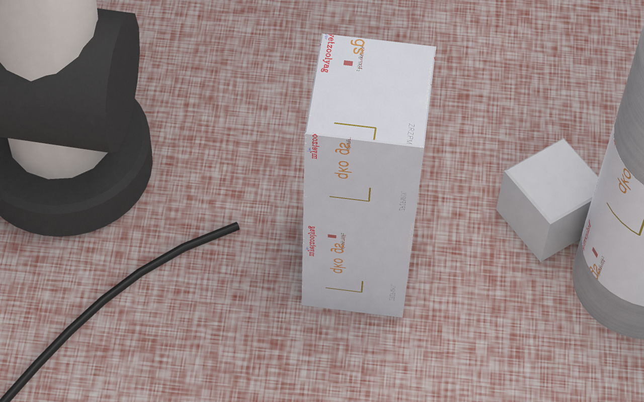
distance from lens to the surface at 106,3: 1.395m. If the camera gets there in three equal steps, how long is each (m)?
0.465m.
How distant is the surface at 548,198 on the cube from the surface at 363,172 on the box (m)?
0.211m.
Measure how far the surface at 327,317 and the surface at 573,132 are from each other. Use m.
0.273m.
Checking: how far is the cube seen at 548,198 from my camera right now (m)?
1.22m.
